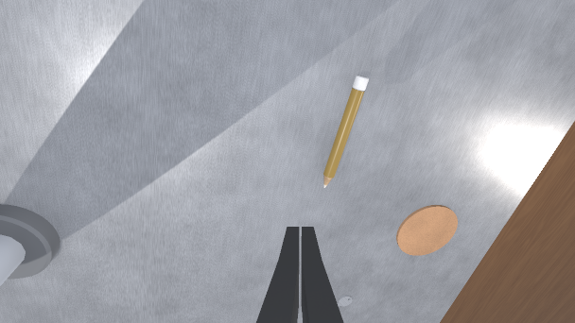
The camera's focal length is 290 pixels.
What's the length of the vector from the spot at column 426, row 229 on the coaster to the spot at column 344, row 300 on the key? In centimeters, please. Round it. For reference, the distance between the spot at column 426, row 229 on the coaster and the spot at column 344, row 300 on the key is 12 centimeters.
12 centimeters.
